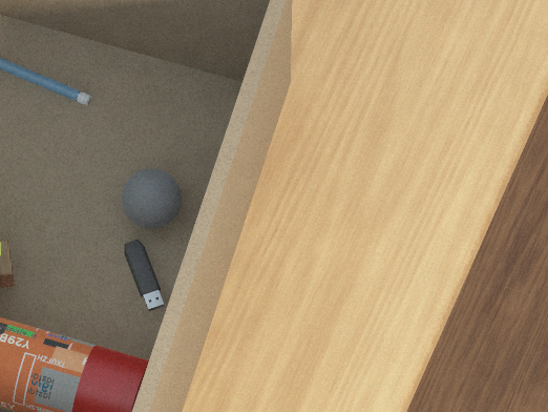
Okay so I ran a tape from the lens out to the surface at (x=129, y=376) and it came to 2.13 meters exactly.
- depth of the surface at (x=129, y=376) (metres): 2.13
